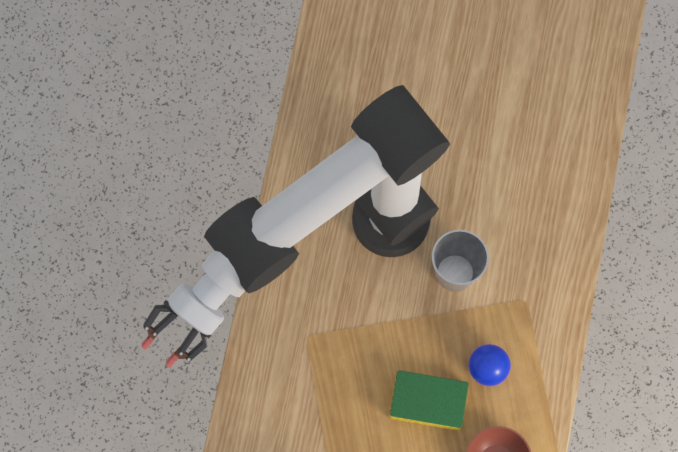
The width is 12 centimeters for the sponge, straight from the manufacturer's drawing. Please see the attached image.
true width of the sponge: 12 centimeters
